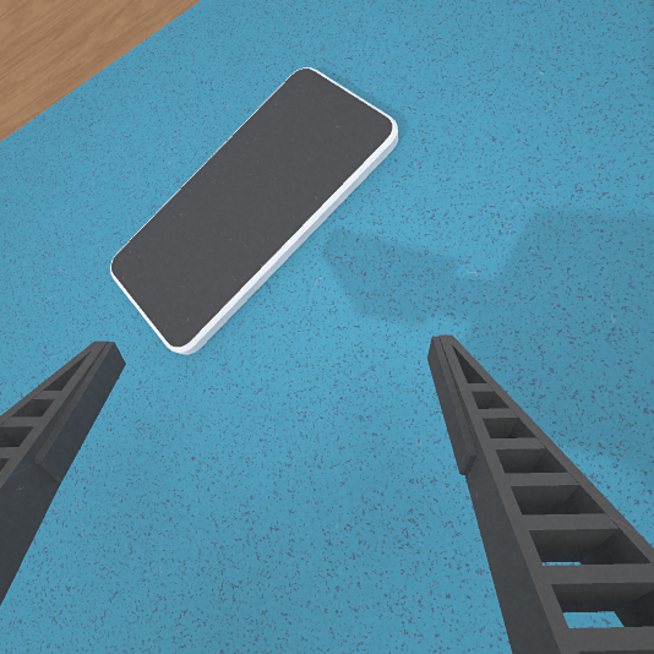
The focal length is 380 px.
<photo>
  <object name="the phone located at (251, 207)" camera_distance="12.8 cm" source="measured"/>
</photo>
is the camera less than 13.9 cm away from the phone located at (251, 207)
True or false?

true

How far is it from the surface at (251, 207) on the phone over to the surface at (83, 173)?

about 8.8 cm

